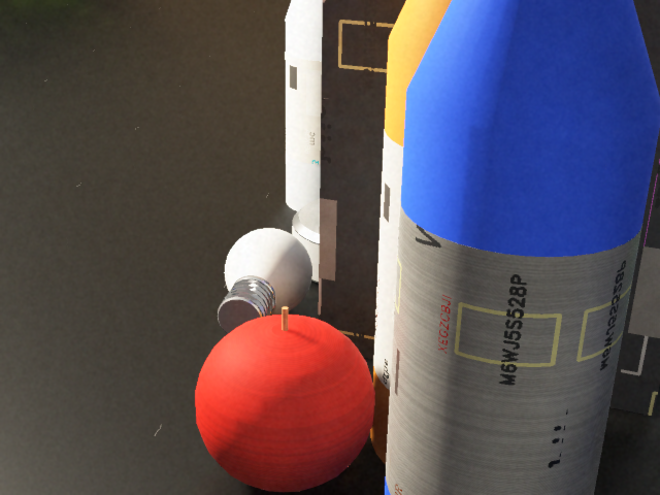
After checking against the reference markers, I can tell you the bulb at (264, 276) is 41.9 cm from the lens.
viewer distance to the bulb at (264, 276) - 41.9 cm.
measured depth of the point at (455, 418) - 24.4 cm.
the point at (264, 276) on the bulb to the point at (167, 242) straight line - 12.9 cm.
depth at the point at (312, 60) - 52.8 cm.
